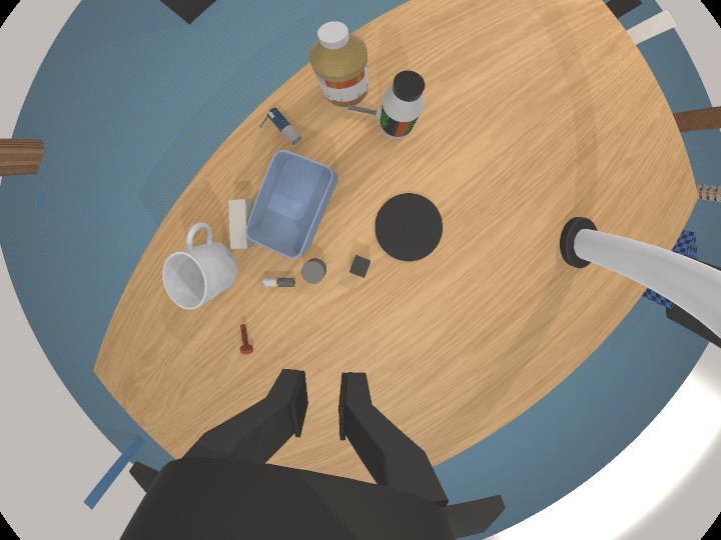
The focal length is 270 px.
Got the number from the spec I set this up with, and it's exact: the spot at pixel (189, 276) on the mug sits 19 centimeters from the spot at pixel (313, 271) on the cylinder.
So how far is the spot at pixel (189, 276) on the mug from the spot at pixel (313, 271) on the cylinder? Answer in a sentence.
No need to estimate: it's 19 centimeters.
